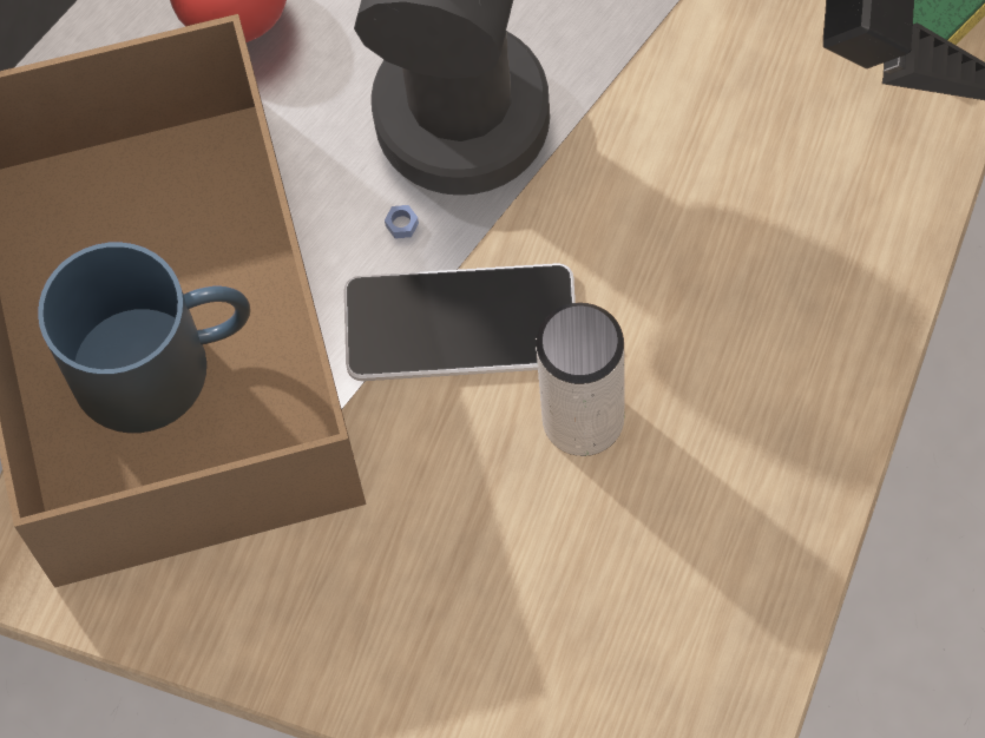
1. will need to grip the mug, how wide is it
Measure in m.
0.12
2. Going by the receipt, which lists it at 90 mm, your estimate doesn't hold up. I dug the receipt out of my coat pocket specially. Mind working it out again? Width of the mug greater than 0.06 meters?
yes
